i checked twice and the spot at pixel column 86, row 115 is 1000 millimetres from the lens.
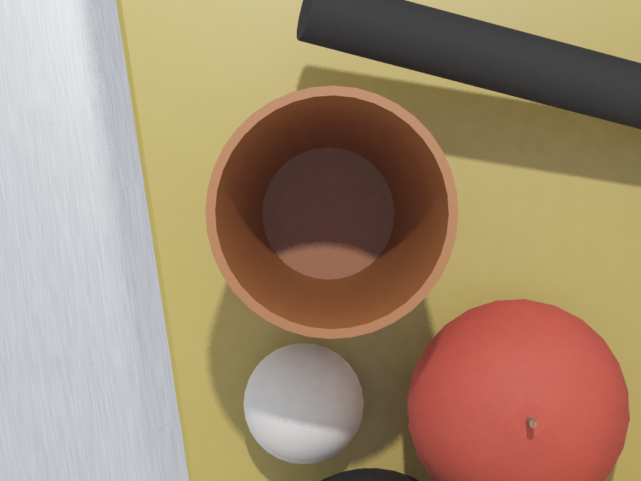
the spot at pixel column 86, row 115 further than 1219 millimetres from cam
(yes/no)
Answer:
No.
